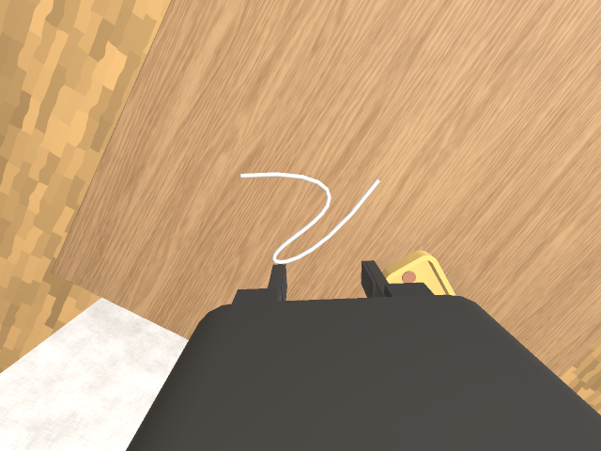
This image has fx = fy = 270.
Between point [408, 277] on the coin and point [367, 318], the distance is 38.2 centimetres.
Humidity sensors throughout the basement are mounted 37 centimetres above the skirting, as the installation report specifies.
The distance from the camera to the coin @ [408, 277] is 41.6 centimetres.
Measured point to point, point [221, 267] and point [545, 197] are 49 centimetres apart.
